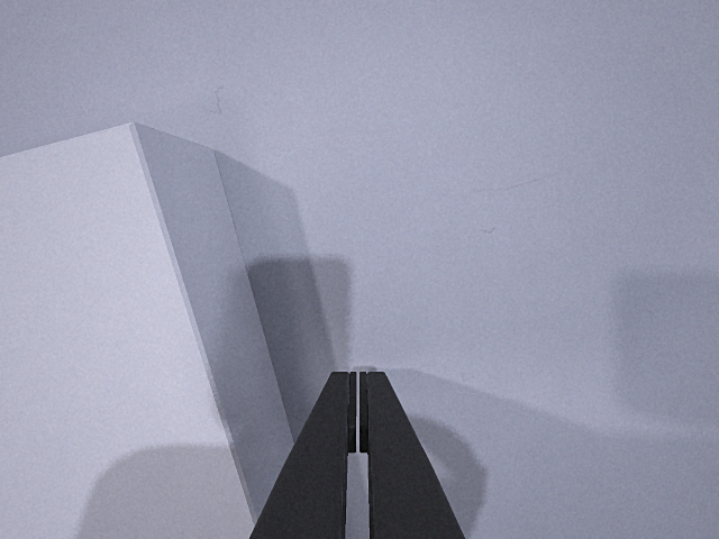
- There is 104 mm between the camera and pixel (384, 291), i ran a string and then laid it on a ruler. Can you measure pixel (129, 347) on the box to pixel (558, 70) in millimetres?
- 130 mm
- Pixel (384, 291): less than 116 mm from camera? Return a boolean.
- True
